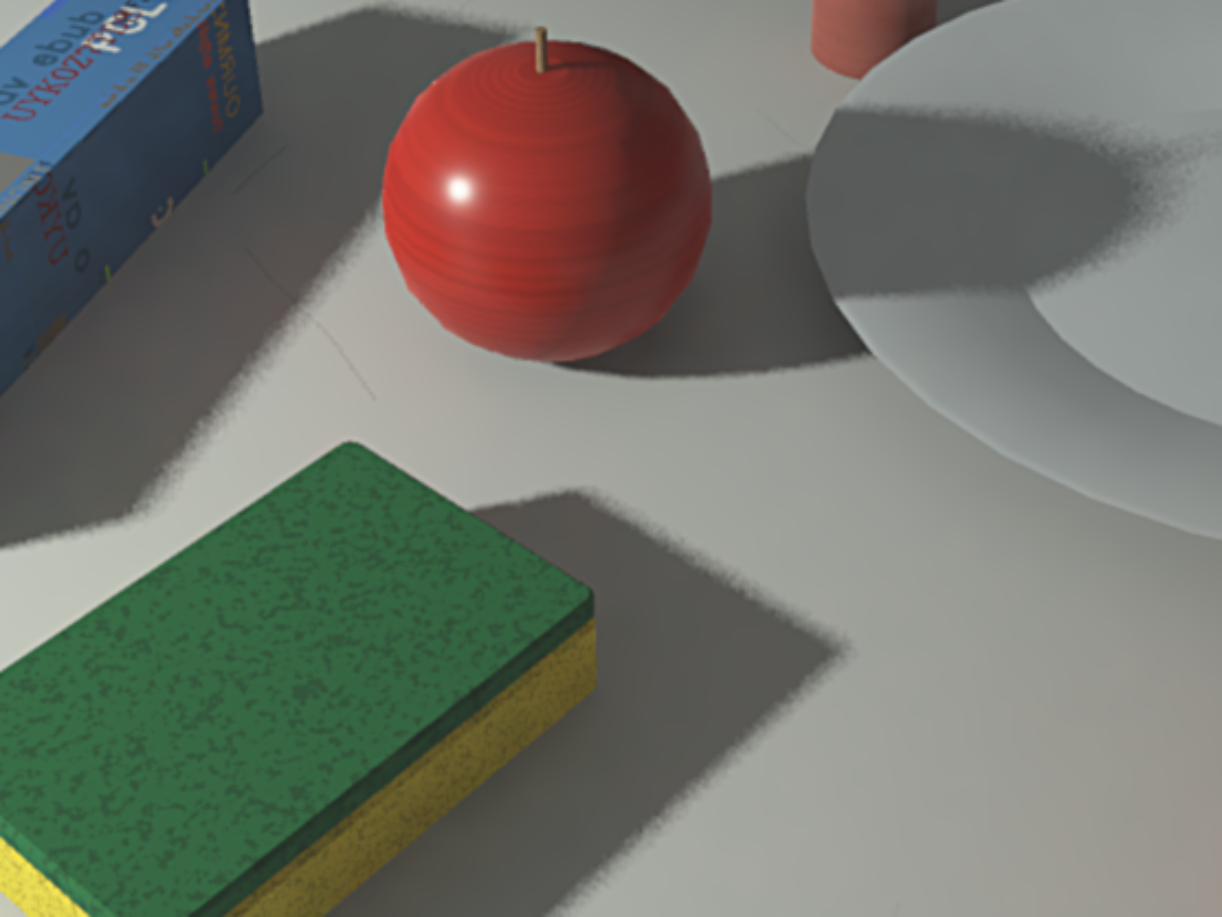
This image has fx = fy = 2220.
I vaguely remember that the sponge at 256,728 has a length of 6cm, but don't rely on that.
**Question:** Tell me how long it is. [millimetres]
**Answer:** 108 millimeters end to end.

